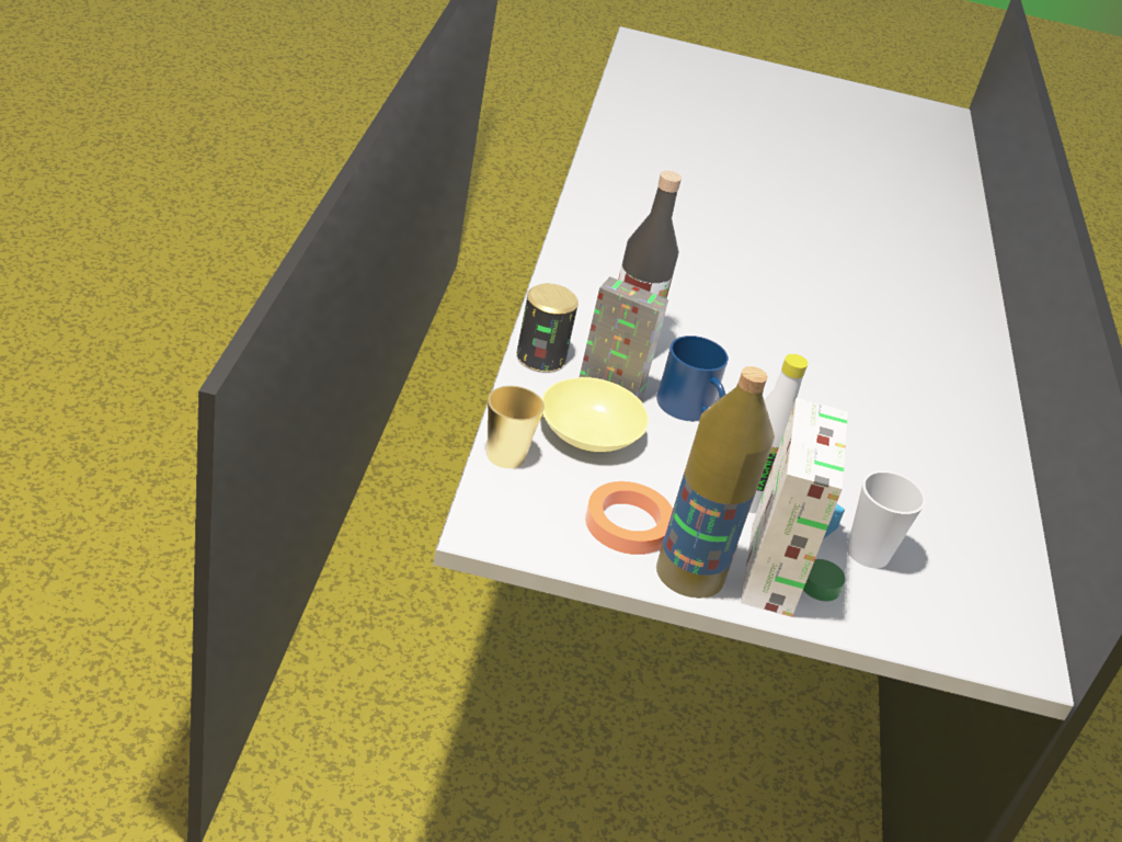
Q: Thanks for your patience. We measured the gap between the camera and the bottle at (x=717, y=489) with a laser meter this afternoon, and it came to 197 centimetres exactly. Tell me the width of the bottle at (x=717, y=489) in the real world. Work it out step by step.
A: Depth = 197.0 cm, as given
Edges: (685, 469), (755, 493)
Size in pixels = sqrt((755 - 685)**2 + (493 - 469)**2) = 74 px
Focal length ~ 1410 px
Physical size = depth * size in pixels / focal length = 197.0 * 74 / 1410 = 10.3 cm
